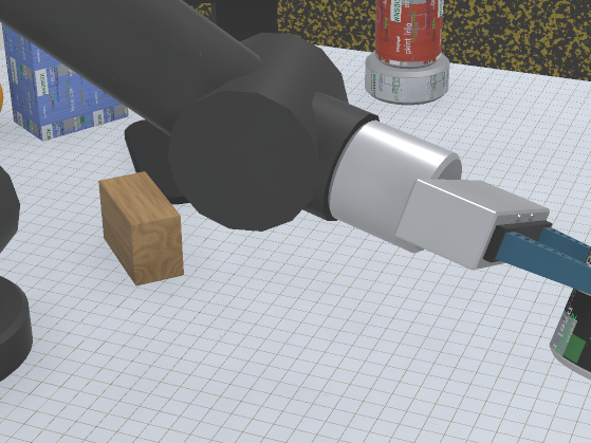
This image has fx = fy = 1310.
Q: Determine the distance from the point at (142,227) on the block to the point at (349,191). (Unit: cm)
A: roughly 21.9cm
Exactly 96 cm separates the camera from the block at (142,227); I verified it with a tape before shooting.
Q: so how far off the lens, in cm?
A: 96cm, as you mentioned.
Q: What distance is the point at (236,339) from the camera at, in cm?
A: That's 91.3cm.
